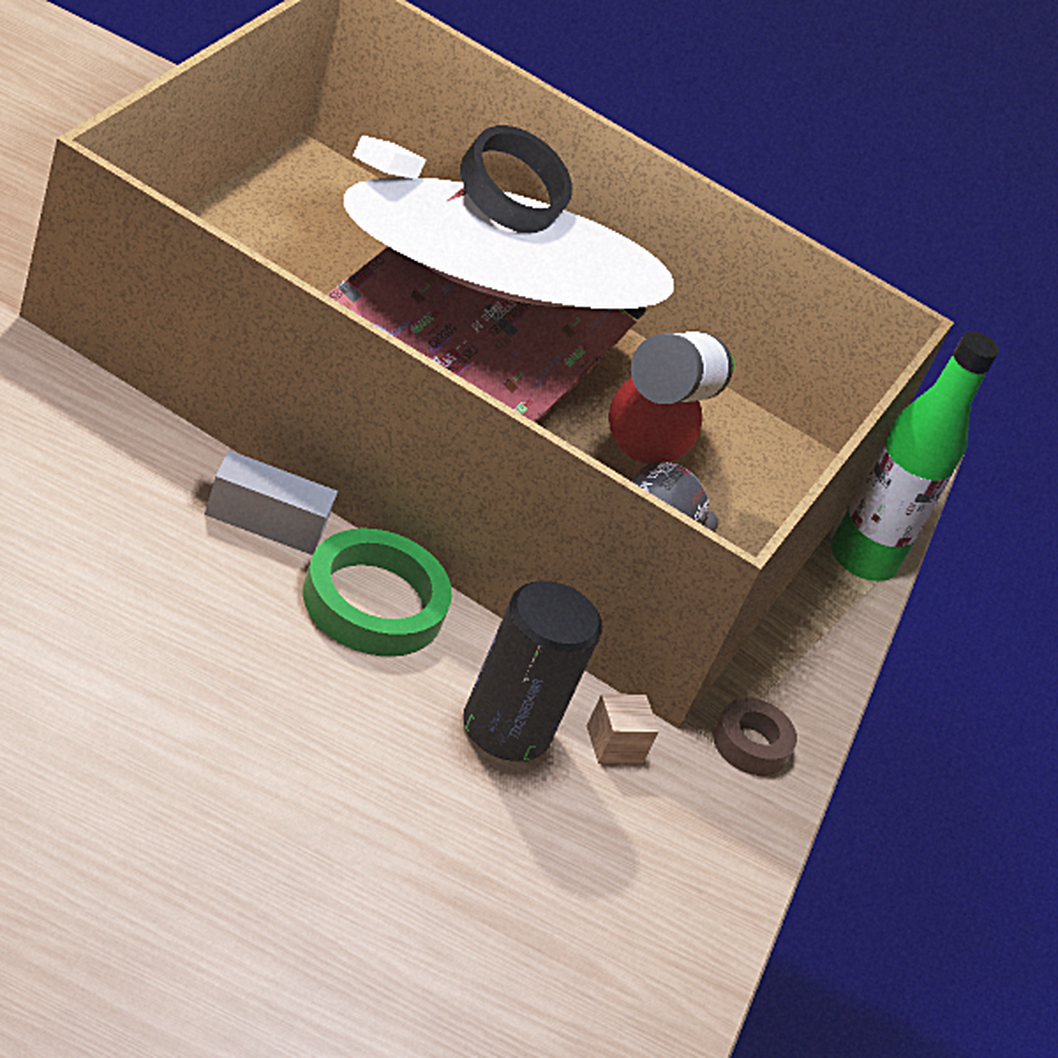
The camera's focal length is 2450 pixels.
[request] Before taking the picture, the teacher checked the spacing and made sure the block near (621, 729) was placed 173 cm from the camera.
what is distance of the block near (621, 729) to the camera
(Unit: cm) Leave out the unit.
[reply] 173
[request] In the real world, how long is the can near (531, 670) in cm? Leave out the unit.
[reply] 13
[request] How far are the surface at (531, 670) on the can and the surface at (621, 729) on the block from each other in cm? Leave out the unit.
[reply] 10
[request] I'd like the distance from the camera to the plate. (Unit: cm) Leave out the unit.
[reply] 194
